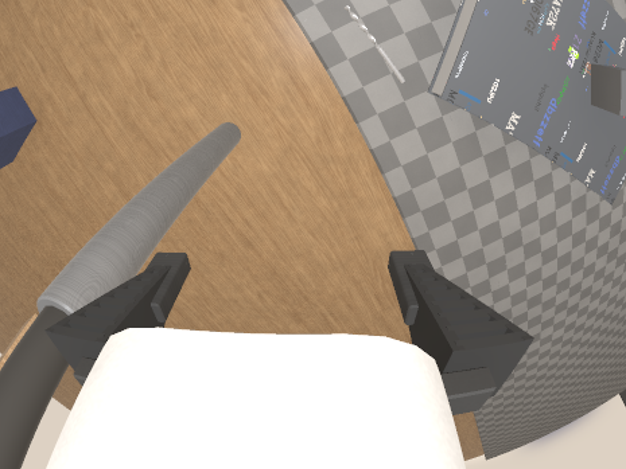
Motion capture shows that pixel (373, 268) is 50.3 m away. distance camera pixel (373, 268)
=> About 50.3 in, going by the photo. Is 50.3 m a typo?
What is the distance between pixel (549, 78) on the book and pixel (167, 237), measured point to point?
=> 52.1 in
